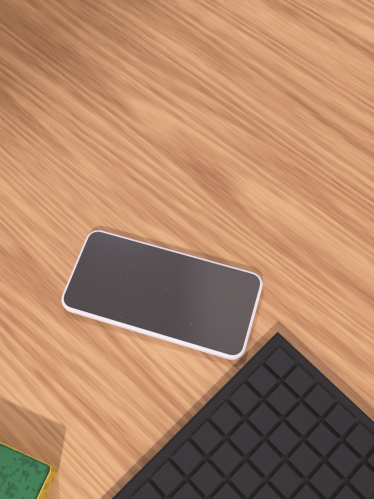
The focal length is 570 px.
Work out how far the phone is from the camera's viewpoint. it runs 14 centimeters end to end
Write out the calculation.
Physical span = 14.0 cm, as given
Edges: (73, 268), (253, 319)
Apparent span = √((253 − 73)² + (319 − 268)²) = 187 px
Depth = focal length × physical span / apparent span = 570 × 14.0 / 187 = 42.7 cm
